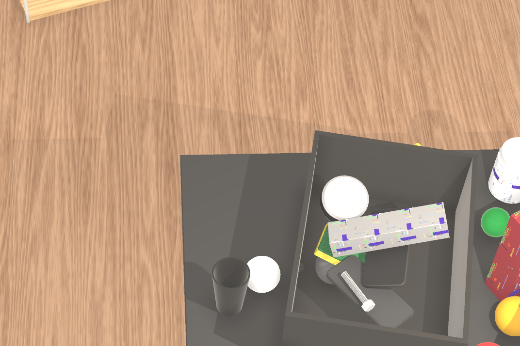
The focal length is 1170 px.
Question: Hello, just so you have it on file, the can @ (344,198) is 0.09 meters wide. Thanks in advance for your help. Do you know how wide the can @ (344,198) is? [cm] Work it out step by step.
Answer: Actual size: about 9.0 cm (as stated)
So the width is 9.0 cm.
